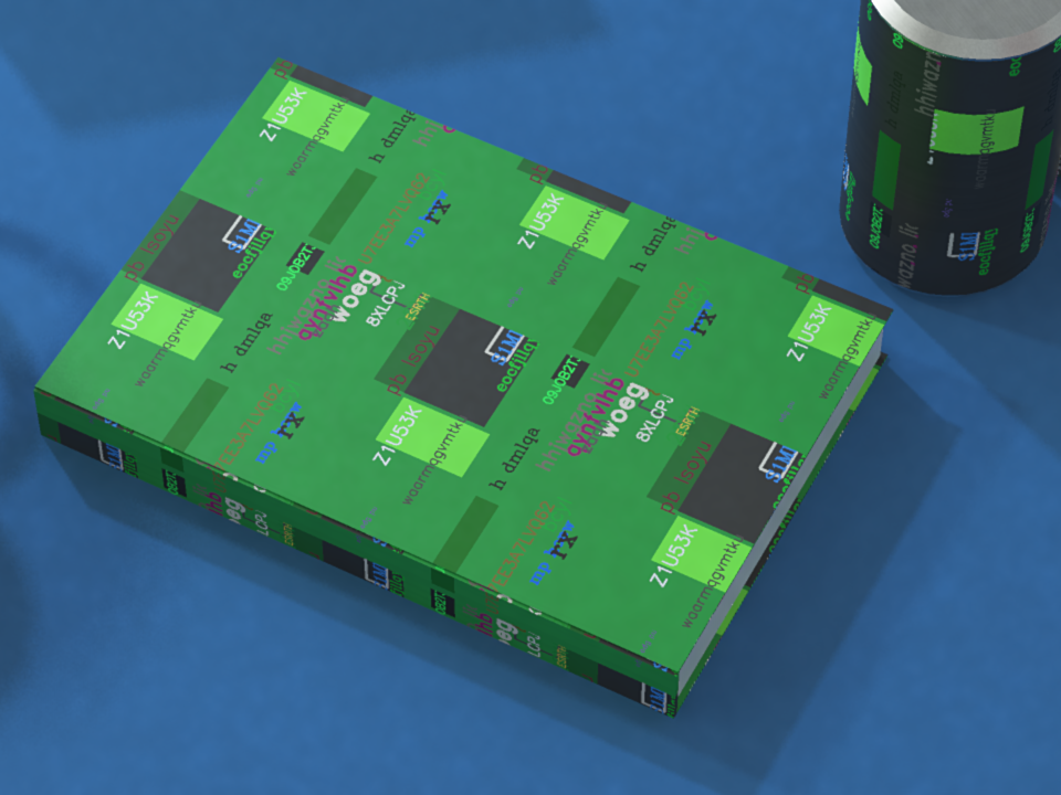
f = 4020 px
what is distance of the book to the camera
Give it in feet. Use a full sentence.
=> In camera coordinates, the book has a depth of 4 feet.
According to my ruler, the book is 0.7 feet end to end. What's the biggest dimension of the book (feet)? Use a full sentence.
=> The span of the book along its longest direction is 0.7 feet.
